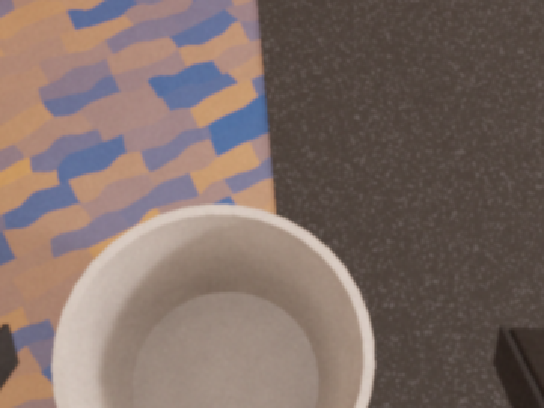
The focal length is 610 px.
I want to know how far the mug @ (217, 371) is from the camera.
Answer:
about 26.7cm
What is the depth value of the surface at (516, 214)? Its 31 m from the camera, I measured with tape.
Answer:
It looks closer to 30.6cm, so I'd double-check that 31 m.
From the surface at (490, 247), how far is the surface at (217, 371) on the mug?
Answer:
about 14.8cm
